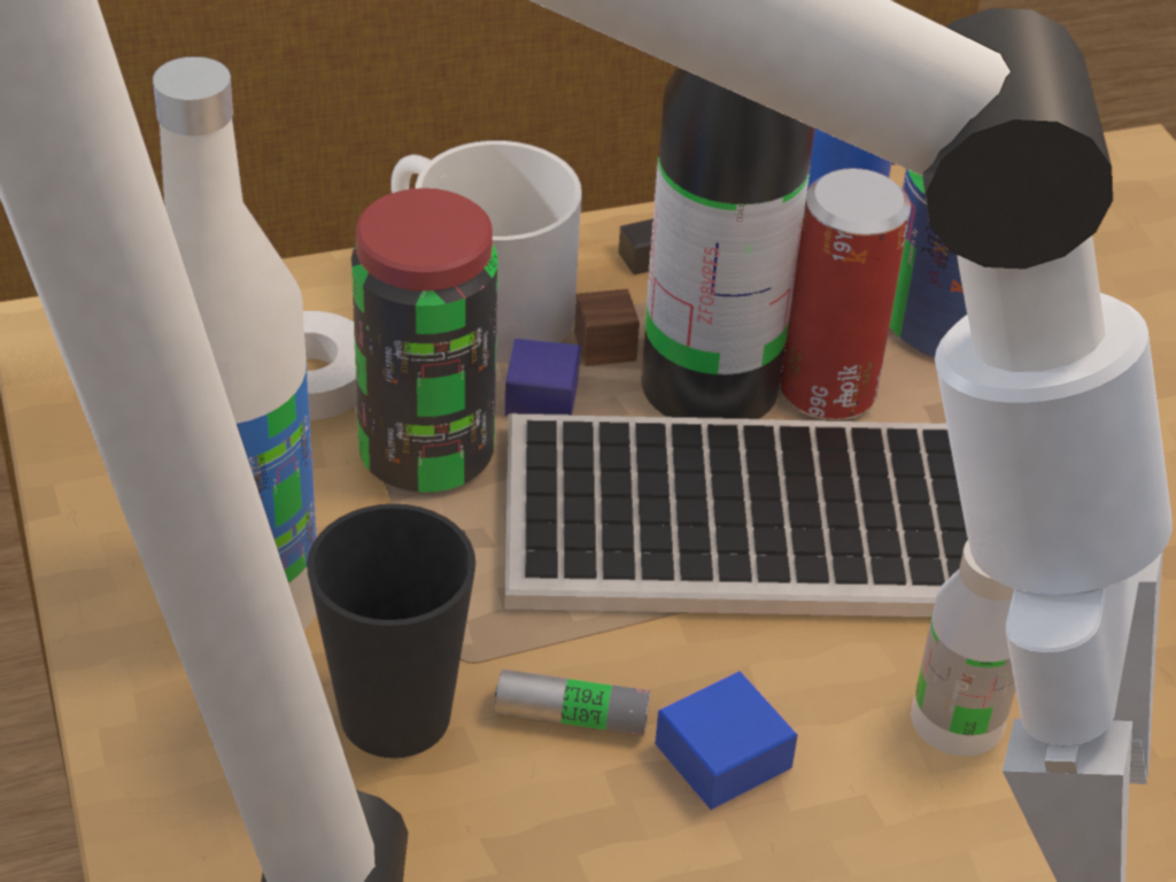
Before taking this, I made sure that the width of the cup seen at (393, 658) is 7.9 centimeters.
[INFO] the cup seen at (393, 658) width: 7.9 centimeters
